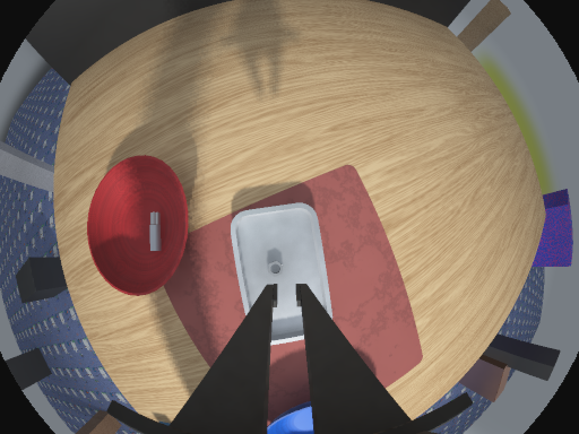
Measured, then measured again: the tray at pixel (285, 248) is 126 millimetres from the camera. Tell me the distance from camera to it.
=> Depth: 126 millimetres.
